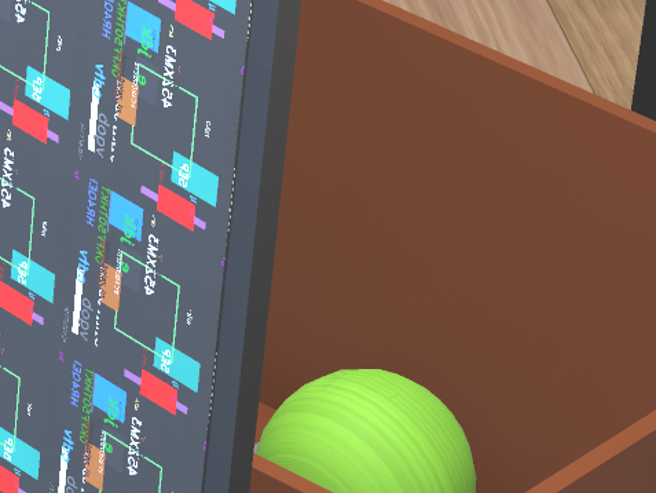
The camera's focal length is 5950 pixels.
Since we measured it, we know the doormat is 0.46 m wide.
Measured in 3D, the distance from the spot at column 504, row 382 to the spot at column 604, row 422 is 0.04 m.
